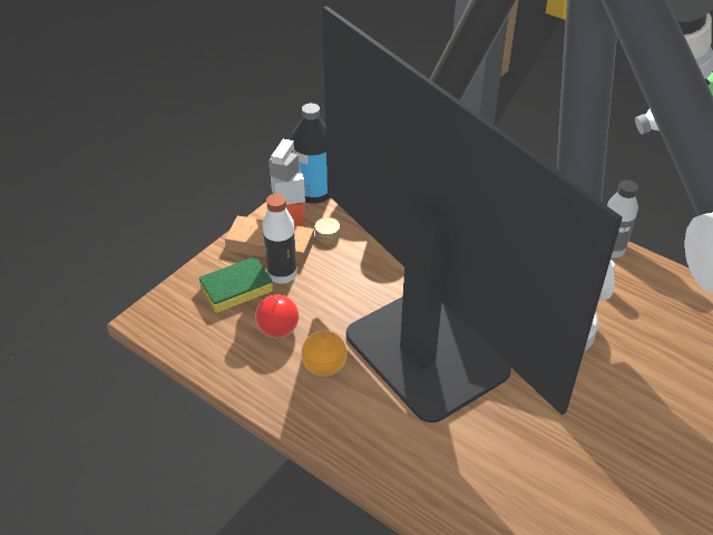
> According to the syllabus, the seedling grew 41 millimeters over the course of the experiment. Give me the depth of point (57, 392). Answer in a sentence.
The range from the camera to point (57, 392) is 2163 millimeters.
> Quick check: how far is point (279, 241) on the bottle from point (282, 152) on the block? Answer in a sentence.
Measured in 3D, the distance from point (279, 241) on the bottle to point (282, 152) on the block is 166 millimeters.
